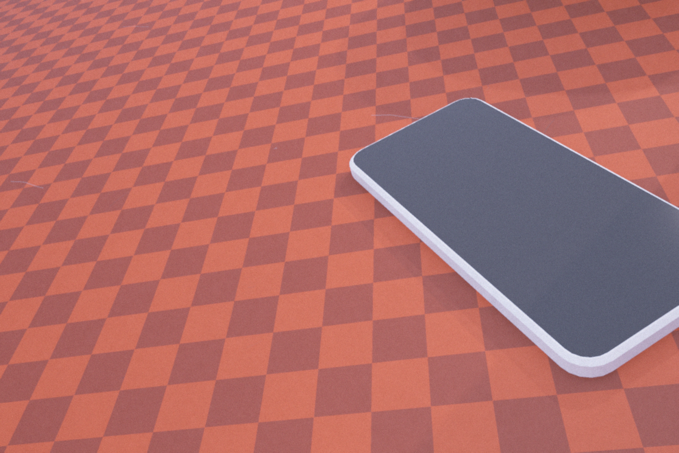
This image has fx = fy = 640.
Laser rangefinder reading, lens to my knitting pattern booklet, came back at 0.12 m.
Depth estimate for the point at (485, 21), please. 0.37 m
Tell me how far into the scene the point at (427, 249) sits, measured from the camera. 0.24 m
